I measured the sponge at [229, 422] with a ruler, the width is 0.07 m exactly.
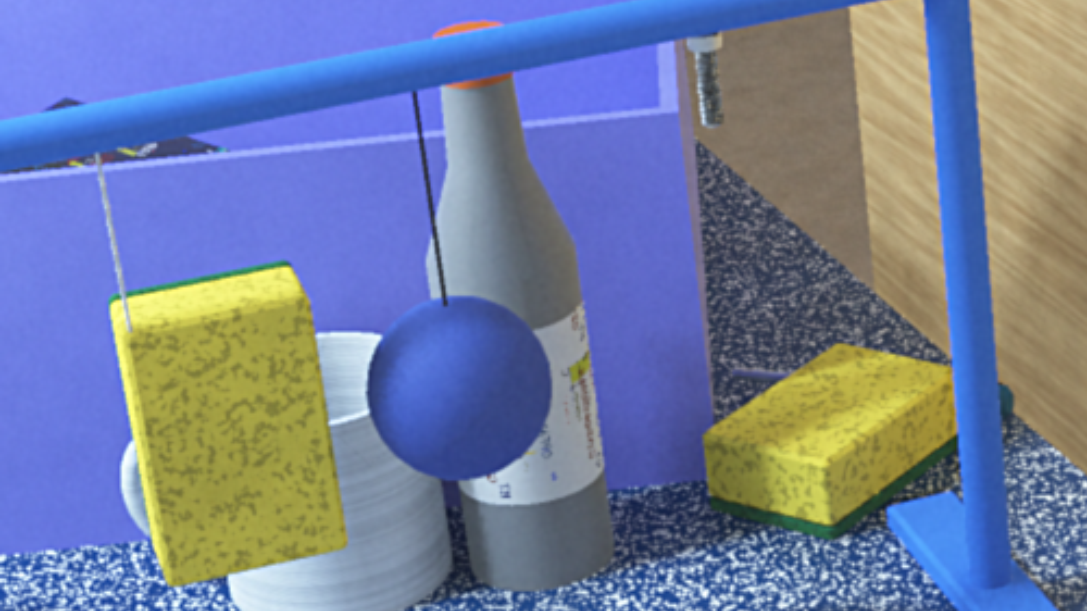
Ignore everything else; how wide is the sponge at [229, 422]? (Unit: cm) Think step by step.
True size ≈ 7.0 cm (your figure)
So the width is 7.0 cm.
